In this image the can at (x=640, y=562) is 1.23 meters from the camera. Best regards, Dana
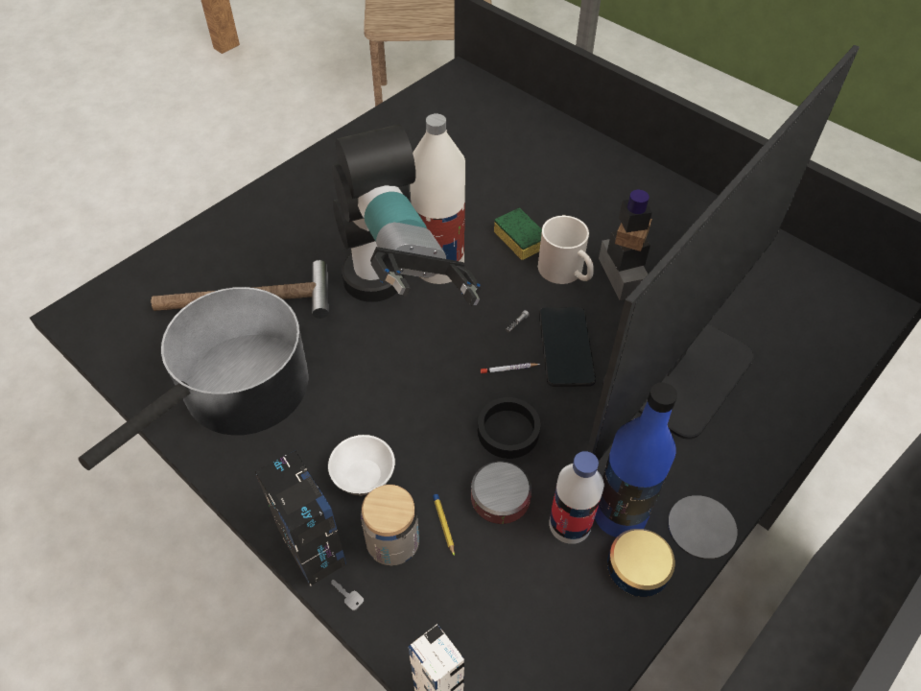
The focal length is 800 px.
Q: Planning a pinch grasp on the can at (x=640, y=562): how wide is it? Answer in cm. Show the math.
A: Distance from the camera ≈ 123.0 cm (as stated)
Edges: (611, 548), (670, 577)
Apparent span = sqrt((670 - 611)^2 + (577 - 548)^2) = 66 px
Physical span = distance from the camera * apparent span / focal length = 123.0 * 66 / 800 = 10.1 cm
